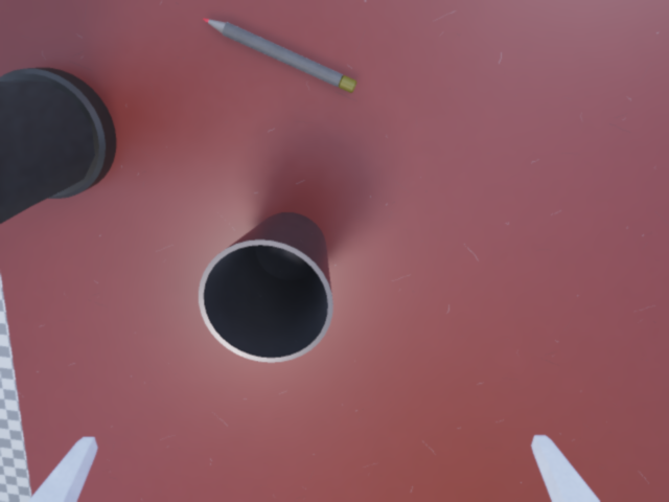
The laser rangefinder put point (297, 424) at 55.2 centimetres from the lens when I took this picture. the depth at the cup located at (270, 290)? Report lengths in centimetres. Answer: 46.8 centimetres.
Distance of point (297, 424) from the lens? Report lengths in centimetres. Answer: 55.2 centimetres.
